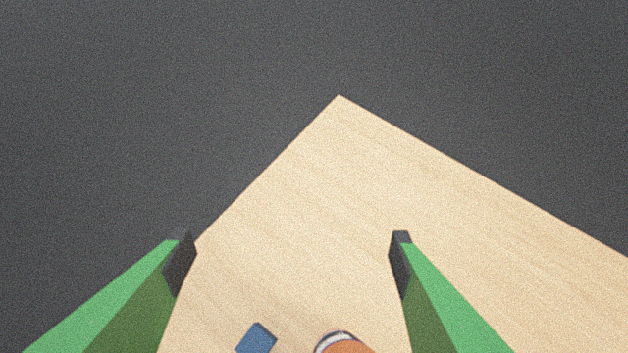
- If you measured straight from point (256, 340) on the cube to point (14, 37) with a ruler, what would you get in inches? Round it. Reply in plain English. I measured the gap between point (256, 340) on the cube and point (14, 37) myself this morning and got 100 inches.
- Between point (256, 340) on the cube and point (14, 37), the distance is 100 inches.
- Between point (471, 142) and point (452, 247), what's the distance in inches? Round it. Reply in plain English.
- Between point (471, 142) and point (452, 247), the distance is 44 inches.
